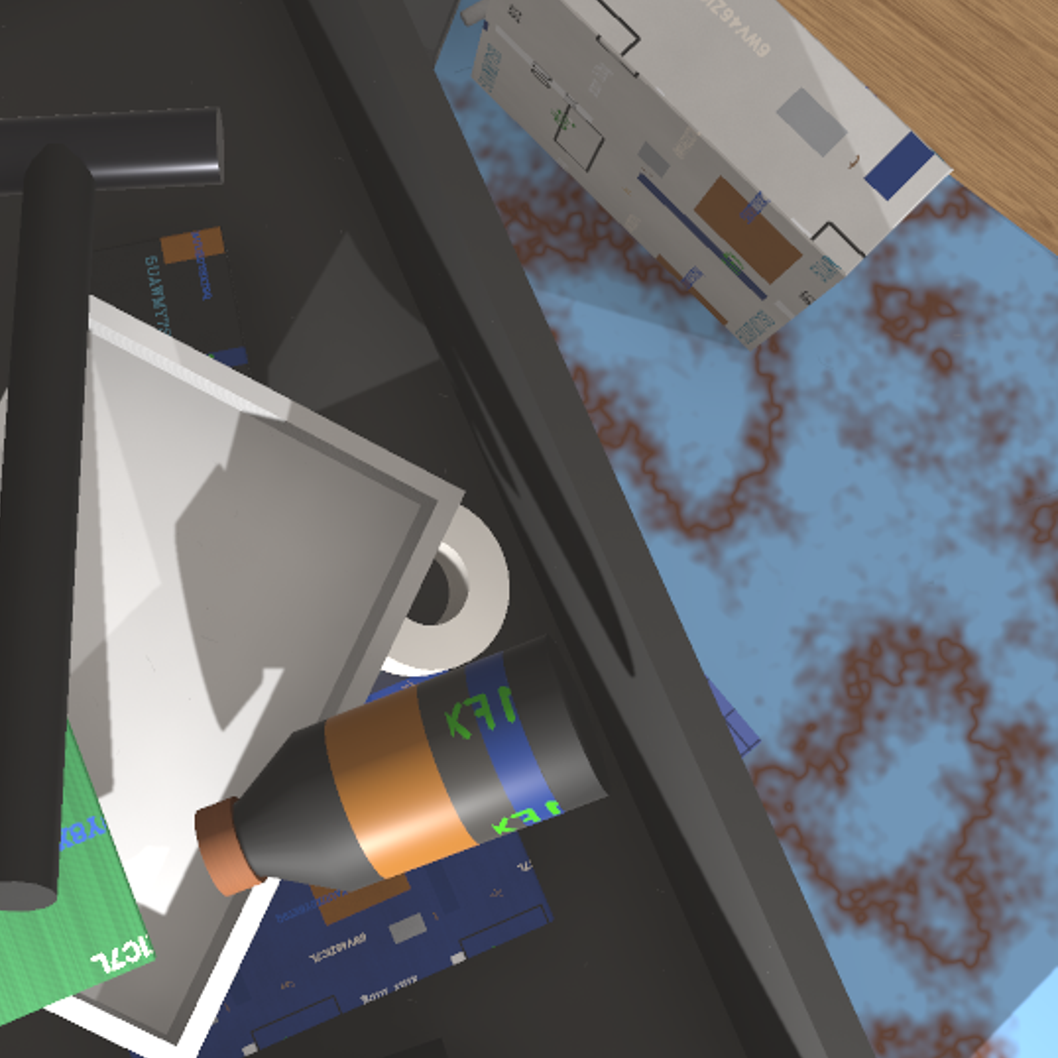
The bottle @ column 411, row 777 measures 2.1 inches across.
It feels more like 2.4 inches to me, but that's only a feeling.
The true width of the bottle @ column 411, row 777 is 2.1 inches.
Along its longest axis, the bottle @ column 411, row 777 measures 5.2 inches.
